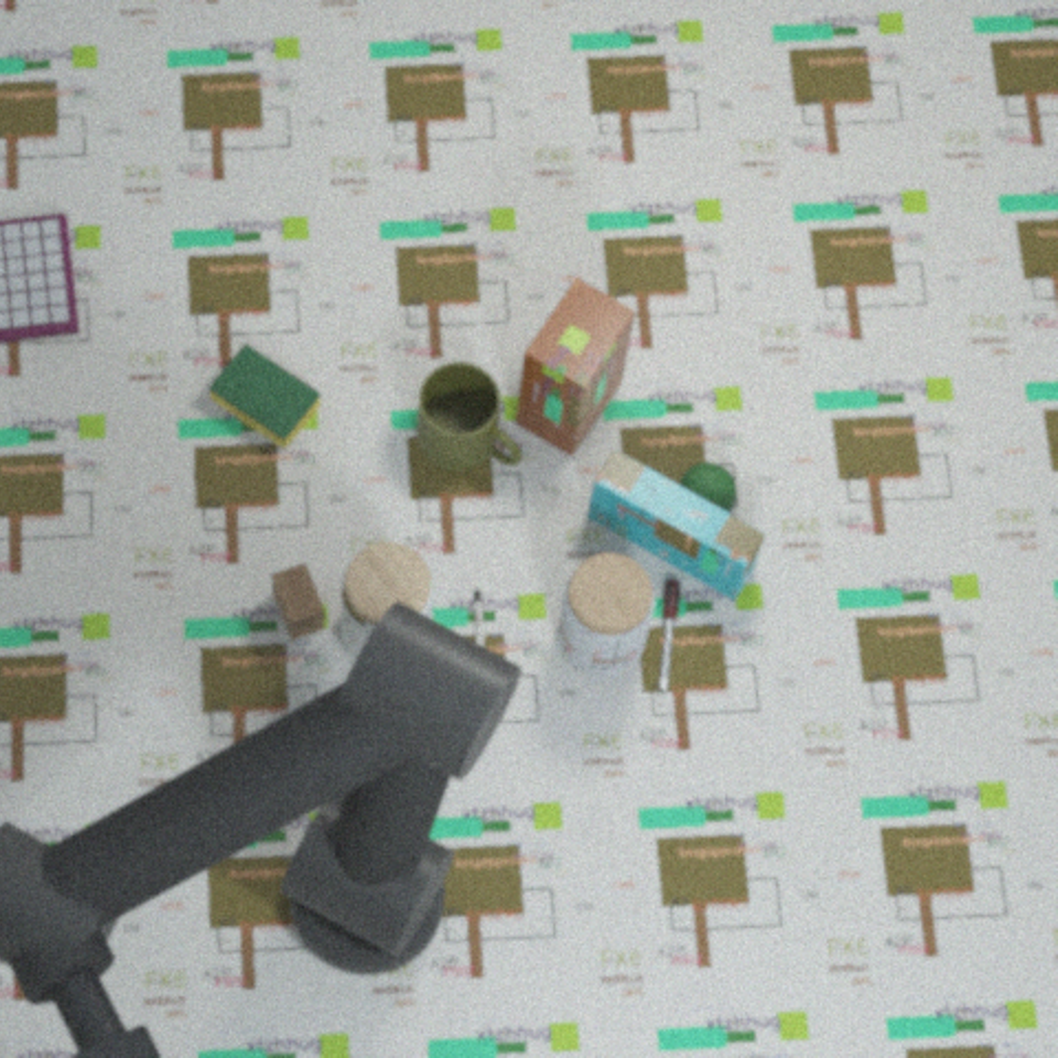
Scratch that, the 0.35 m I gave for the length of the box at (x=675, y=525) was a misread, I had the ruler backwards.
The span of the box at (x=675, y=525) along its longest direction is 0.17 m.
